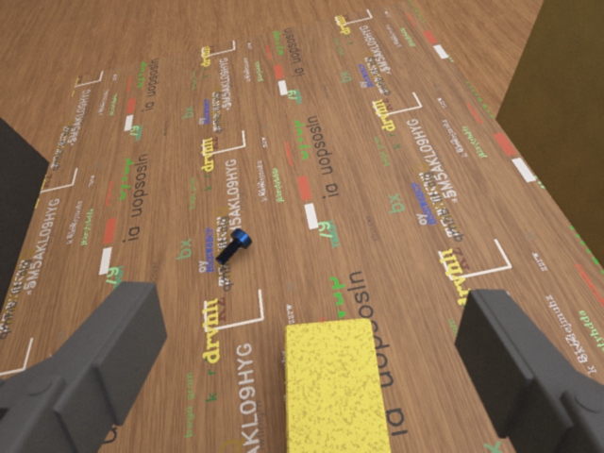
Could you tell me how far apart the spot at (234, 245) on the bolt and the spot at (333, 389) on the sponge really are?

16.7 cm

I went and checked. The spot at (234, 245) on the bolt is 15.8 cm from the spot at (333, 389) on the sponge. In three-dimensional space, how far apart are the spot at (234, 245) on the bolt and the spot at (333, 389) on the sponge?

15.8 cm

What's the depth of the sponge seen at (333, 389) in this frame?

23.7 cm

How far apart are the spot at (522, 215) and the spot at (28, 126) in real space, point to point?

200.1 cm

